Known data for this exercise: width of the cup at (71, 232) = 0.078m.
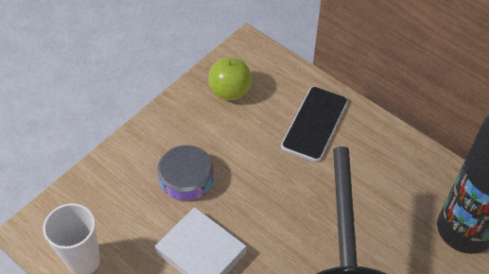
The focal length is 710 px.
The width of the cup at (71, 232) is 0.078m.
